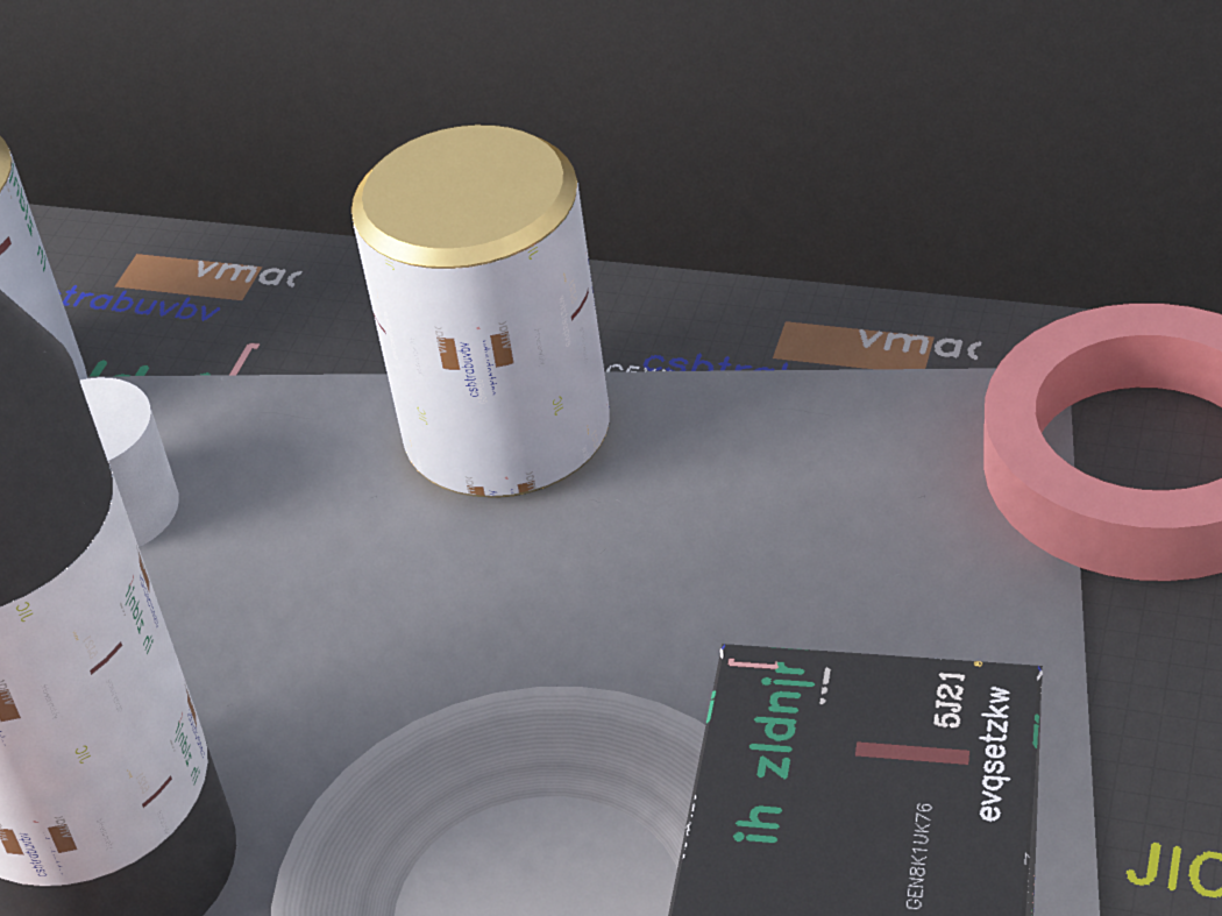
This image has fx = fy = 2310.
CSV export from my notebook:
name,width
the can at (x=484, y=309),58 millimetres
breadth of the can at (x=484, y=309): 58 millimetres.
